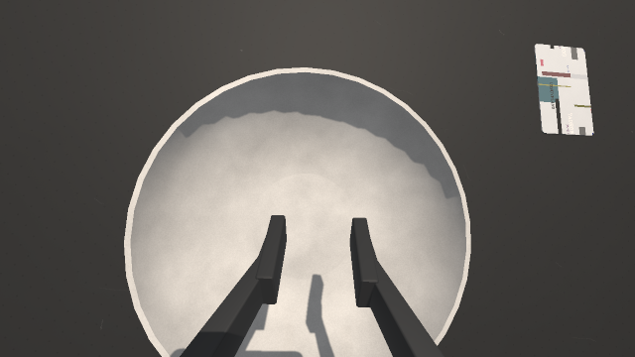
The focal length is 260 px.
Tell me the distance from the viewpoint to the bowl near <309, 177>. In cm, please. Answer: 19.8 cm
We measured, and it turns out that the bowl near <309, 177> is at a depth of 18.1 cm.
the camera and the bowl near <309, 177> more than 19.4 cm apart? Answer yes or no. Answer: no
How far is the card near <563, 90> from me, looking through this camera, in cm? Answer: 21.9 cm
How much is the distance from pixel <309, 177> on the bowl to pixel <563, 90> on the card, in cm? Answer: 23.1 cm
